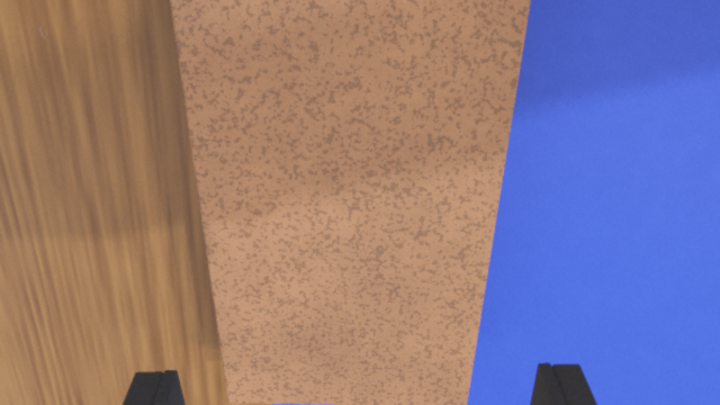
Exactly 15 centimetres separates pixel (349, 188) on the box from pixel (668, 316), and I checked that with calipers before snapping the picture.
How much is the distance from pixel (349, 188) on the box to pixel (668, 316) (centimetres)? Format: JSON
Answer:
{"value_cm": 15}
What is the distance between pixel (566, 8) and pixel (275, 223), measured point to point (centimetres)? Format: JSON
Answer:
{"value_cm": 10.9}
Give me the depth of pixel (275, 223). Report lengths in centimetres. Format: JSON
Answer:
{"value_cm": 18.6}
